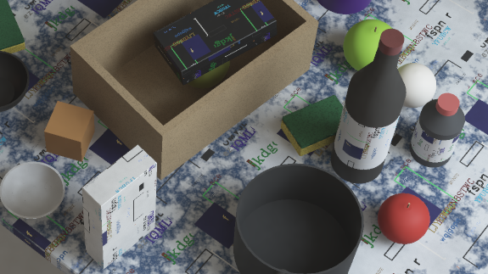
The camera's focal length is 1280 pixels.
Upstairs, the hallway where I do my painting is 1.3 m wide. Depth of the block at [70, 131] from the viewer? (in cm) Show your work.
True size ≈ 6.9 cm
Edge pixels: (48, 124), (92, 137)
Size in pixels = √((92 − 48)² + (137 − 124)²) = 46 px
Depth = focal length × true size ÷ size in pixels = 1280 × 6.9 ÷ 46 = 192.0 cm
